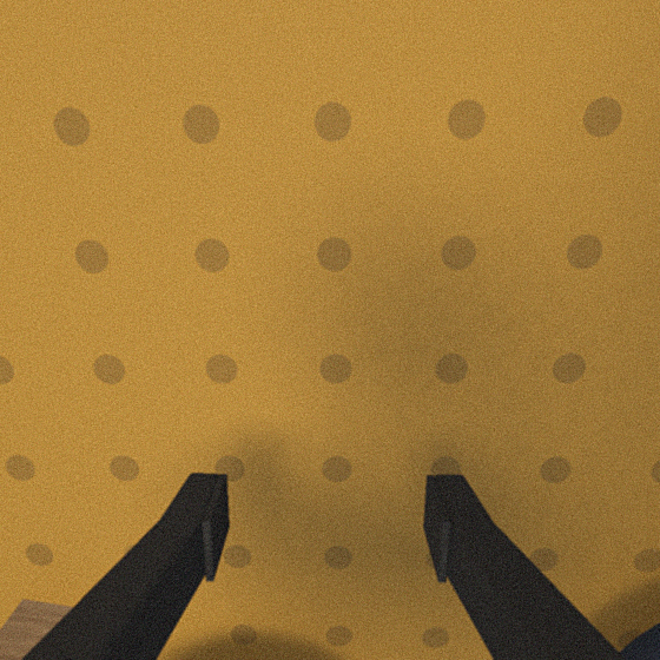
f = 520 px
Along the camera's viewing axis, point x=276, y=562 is 213 millimetres out.
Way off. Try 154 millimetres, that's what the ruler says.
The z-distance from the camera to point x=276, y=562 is 154 millimetres.
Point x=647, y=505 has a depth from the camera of 144 millimetres.
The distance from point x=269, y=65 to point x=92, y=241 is 58 millimetres.
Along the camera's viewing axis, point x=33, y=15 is 112 millimetres out.
